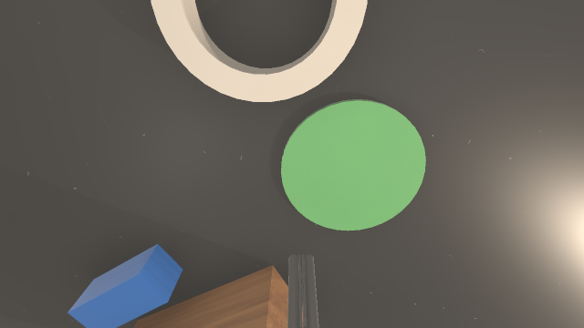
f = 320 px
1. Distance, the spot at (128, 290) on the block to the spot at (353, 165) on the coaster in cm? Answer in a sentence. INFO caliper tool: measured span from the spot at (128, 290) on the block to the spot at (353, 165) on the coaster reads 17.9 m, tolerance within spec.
That 17.9 m doesn't fit this picture. I'd estimate 17.9 centimeters.
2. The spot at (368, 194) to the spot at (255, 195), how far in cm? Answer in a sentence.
My estimate is 7.9 centimeters.
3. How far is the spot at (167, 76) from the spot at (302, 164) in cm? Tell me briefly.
Around 10 centimeters, point to point.
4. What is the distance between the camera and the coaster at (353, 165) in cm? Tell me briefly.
21 centimeters.
